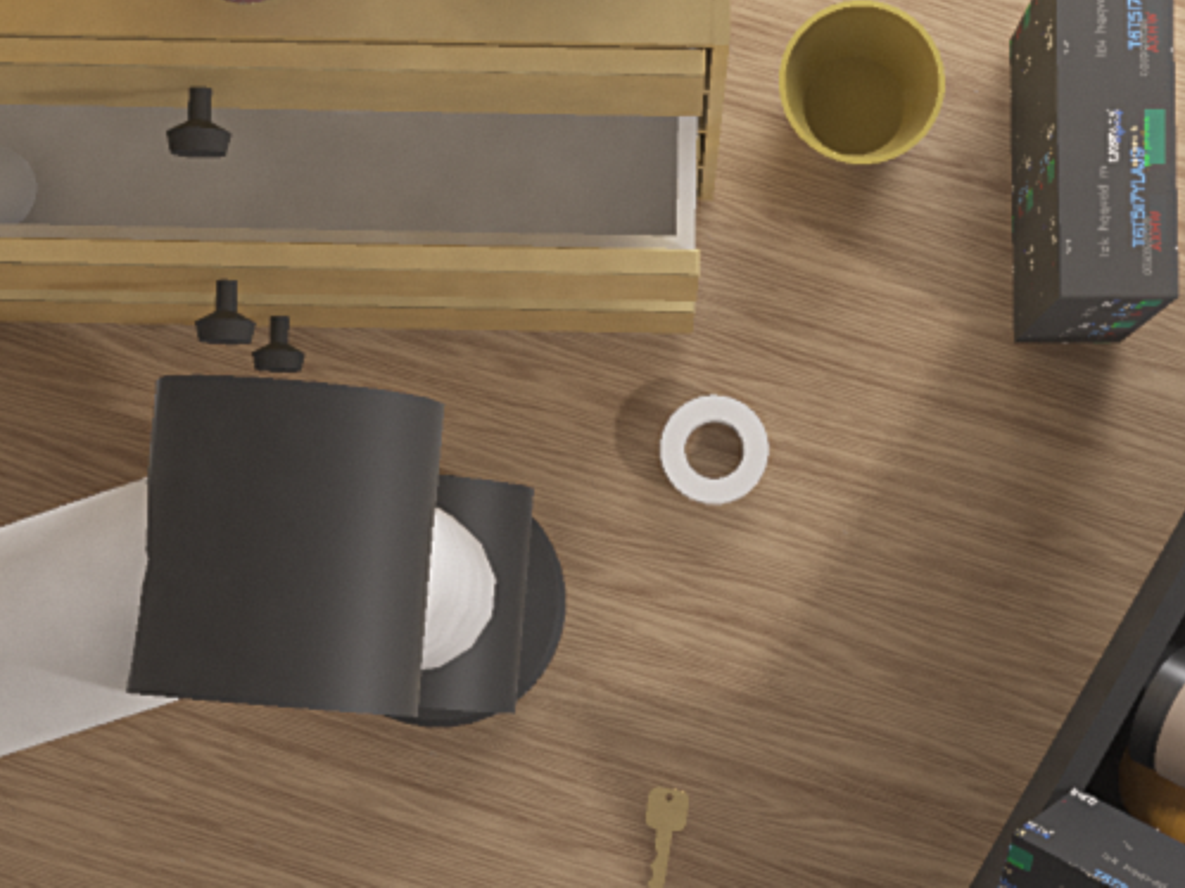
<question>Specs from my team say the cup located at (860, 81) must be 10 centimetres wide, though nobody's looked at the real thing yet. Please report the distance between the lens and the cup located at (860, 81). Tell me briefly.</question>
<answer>184 centimetres.</answer>
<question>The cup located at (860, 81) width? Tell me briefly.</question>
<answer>8 centimetres</answer>
